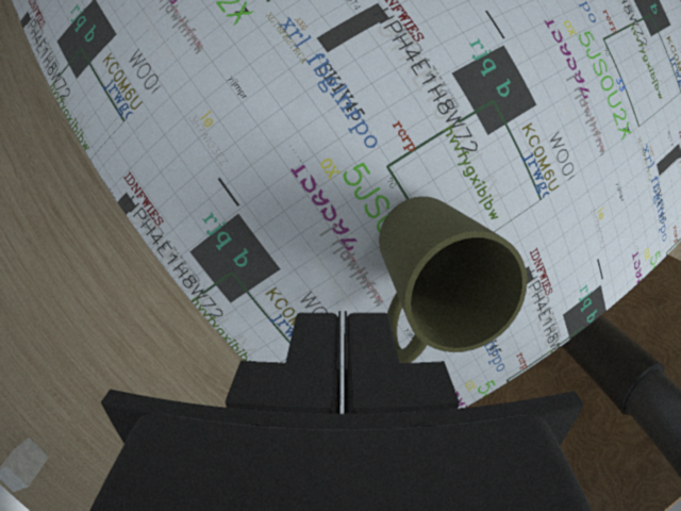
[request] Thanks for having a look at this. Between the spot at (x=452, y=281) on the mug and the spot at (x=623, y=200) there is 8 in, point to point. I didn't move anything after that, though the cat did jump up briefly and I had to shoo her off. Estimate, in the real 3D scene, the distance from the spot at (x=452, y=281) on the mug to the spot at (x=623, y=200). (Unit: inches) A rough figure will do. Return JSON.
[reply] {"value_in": 8}
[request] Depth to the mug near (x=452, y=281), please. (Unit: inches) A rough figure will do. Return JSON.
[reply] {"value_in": 9}
